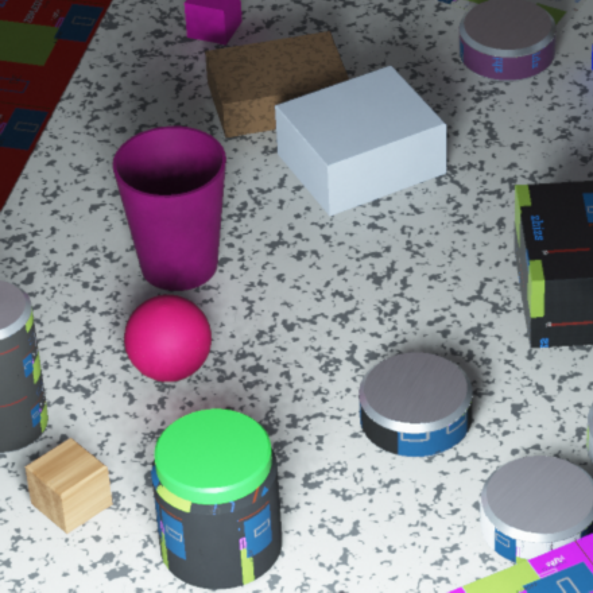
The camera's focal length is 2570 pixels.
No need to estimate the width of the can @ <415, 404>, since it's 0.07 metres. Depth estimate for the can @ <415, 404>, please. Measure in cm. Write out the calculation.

Real size ≈ 7.0 cm, as given
Edges: (359, 404), (472, 404)
Size in the image = 472 − 359 = 113 px
Distance from the camera = focal length × real size / size in the image = 2570 × 7.0 / 113 = 159.2 cm
